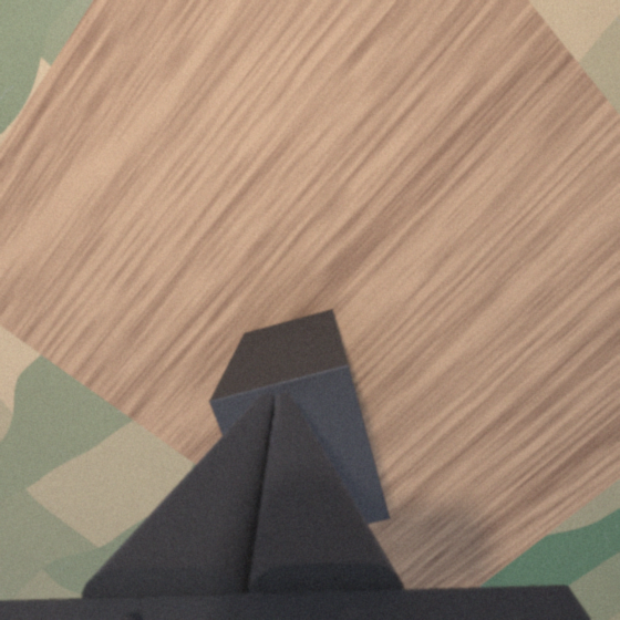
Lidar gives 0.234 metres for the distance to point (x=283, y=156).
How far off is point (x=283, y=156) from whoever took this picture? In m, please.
0.234 metres
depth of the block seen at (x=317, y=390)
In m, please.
0.167 metres
